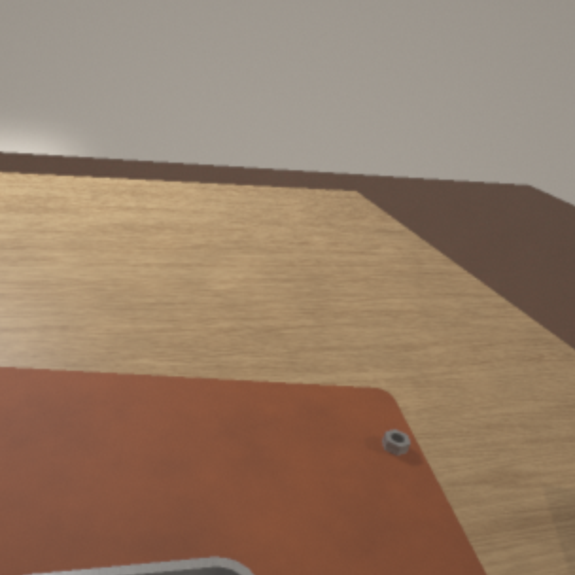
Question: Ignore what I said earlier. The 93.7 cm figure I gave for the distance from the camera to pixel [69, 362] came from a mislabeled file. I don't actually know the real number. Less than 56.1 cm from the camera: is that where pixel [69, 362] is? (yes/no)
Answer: Yes.

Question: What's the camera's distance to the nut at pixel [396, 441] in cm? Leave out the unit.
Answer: 39.1

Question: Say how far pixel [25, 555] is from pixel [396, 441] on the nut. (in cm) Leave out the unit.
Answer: 24.9

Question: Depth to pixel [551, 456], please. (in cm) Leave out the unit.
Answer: 41.1

